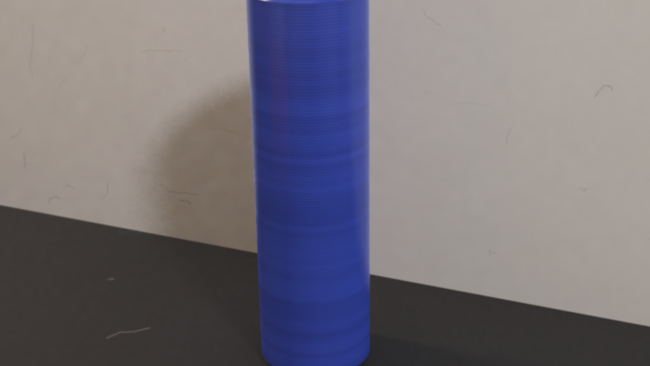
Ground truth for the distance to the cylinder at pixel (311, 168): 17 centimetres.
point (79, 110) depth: 23.5 centimetres
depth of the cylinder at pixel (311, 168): 17 centimetres
